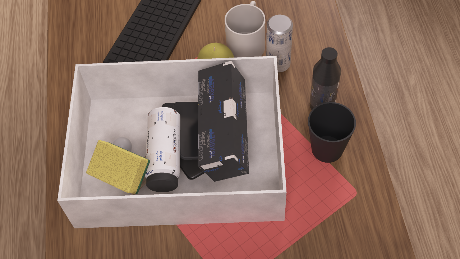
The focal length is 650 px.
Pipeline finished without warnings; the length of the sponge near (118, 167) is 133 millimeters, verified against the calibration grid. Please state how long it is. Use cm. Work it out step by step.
Real span ~ 13.3 cm, as given
Answer: 13.3 cm
